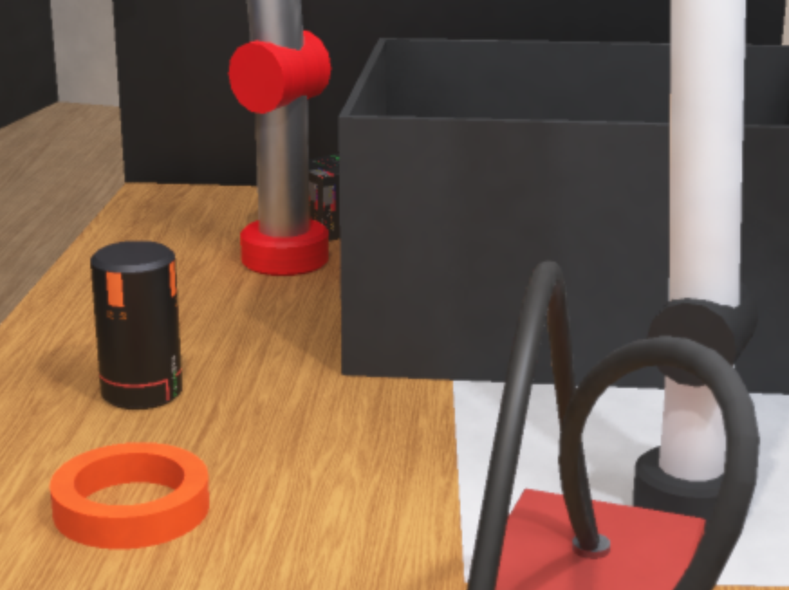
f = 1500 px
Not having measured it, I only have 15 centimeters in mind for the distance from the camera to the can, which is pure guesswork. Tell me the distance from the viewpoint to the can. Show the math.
True size ≈ 13.2 cm
Opposite edges: (131, 240), (141, 408)
Size in the image = sqrt((141 - 131)^2 + (408 - 240)^2) = 168 px
Depth = focal length * true size / size in the image = 1500 * 13.2 / 168 = 117.9 cm
